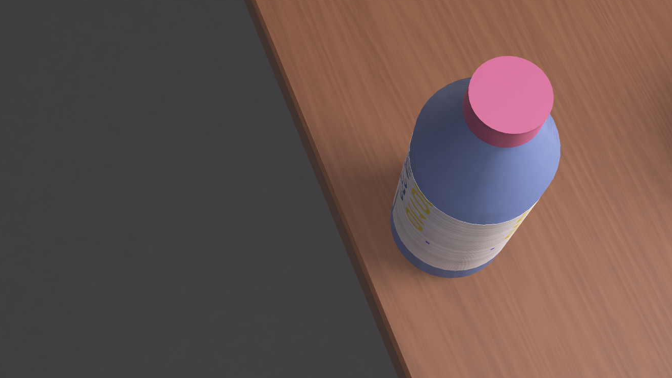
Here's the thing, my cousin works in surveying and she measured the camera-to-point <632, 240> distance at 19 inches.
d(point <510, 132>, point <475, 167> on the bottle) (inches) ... 1
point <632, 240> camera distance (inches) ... 19
